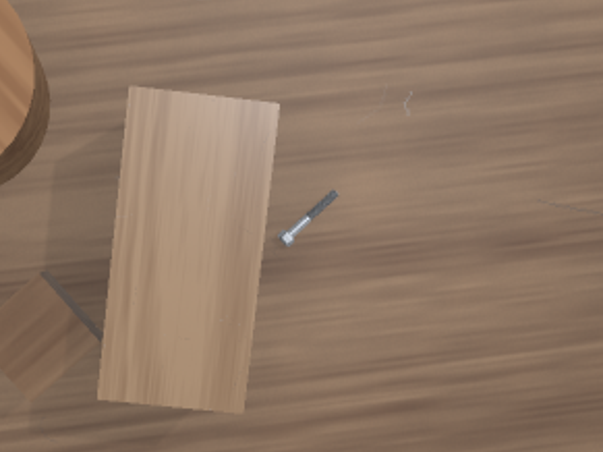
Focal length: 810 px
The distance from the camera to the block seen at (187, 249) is 0.203 m.
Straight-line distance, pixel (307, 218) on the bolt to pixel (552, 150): 0.082 m.
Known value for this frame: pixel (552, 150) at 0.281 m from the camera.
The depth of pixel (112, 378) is 0.198 m.
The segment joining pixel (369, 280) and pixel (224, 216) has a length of 0.077 m.
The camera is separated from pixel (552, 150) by 0.281 m.
